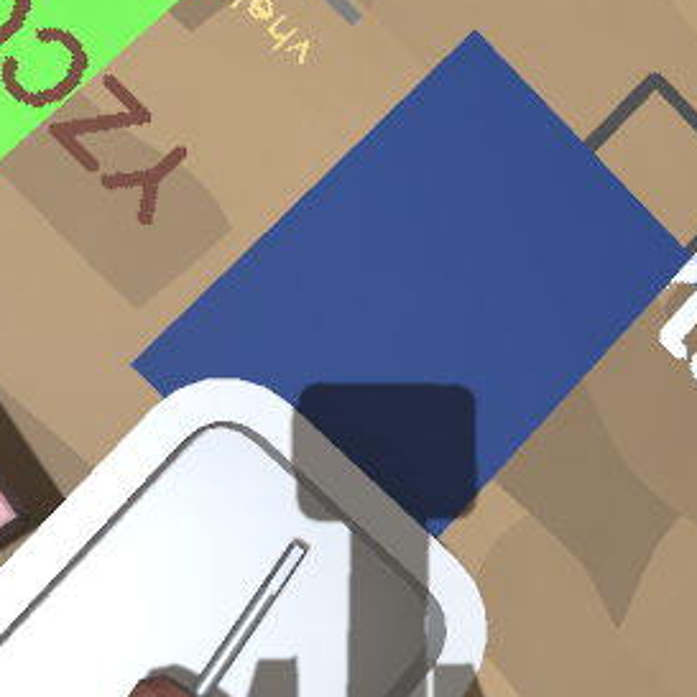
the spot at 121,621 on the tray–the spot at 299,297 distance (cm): 7.3
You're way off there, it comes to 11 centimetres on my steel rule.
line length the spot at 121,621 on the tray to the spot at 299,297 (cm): 11
